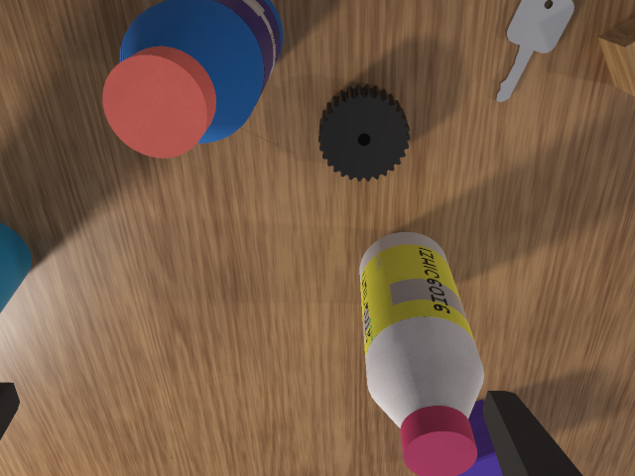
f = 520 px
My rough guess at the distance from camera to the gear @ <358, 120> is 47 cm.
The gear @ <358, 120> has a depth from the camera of 26.3 cm.
